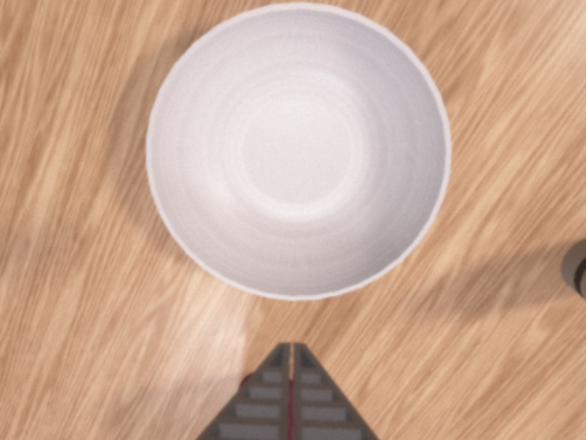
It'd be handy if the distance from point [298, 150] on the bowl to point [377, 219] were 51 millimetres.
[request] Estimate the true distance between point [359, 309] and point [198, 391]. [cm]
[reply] ~15.5cm.
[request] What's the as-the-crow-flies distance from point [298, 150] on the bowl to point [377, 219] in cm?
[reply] ~6.8cm.
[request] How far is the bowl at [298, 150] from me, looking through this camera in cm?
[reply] ~26.4cm.
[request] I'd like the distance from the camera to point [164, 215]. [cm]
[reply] ~23.9cm.
